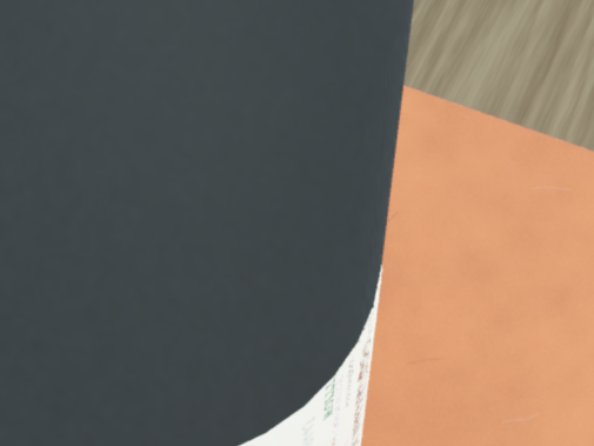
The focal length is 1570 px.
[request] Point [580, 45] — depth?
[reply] The camera sees point [580, 45] at a depth of 1.819 metres.
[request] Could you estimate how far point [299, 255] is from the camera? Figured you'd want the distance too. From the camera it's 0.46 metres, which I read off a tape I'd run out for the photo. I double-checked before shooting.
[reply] Measured from the camera, point [299, 255] is 0.46 metres away.
